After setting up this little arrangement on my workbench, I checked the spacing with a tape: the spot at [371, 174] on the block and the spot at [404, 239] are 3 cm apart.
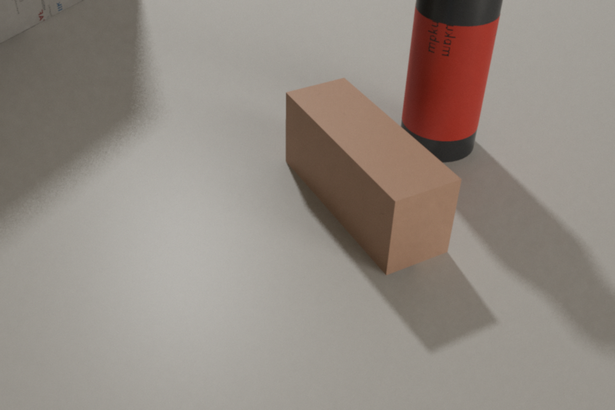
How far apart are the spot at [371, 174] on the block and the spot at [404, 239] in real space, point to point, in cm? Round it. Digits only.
3

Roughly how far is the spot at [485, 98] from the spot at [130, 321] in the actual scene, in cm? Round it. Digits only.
24

